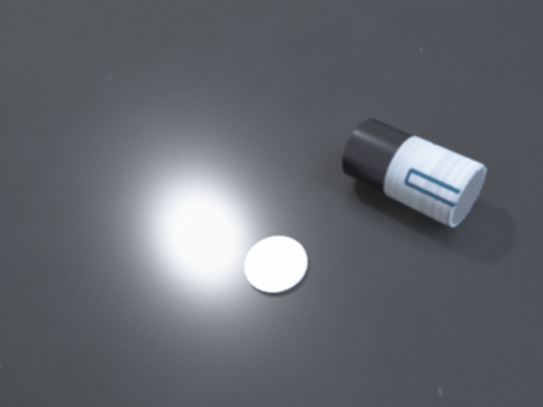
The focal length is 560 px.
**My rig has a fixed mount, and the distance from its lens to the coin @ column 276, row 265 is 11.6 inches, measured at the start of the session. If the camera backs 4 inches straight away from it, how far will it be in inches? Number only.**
15.6

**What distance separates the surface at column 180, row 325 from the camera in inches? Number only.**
11.3

